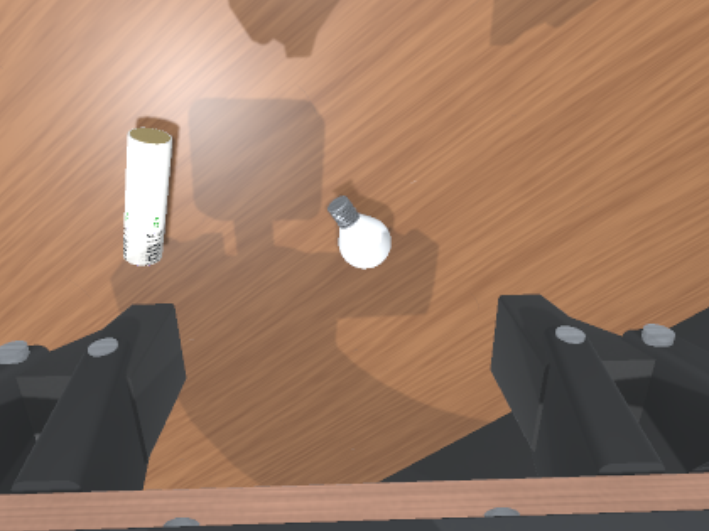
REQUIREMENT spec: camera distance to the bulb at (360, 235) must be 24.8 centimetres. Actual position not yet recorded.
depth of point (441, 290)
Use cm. About 28.7 centimetres
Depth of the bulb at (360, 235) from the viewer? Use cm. About 22.9 centimetres
